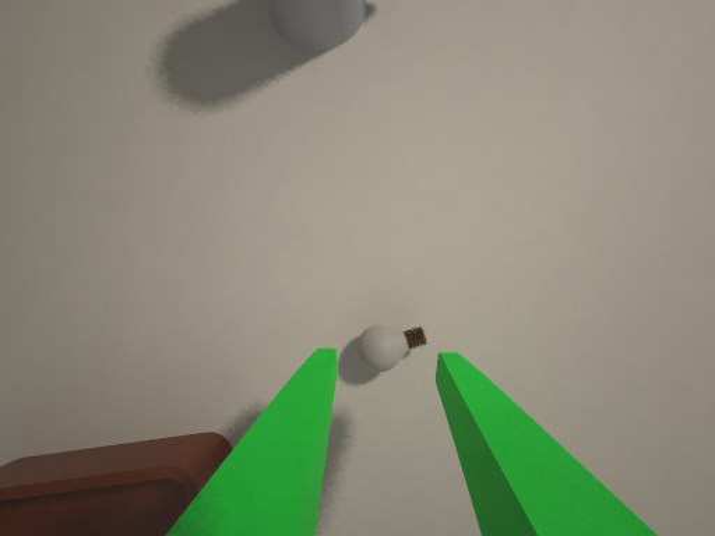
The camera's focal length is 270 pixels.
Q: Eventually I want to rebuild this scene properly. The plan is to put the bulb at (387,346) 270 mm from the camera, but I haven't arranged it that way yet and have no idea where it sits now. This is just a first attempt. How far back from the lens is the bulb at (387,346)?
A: Around 147 mm
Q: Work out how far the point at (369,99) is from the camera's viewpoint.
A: Around 197 mm
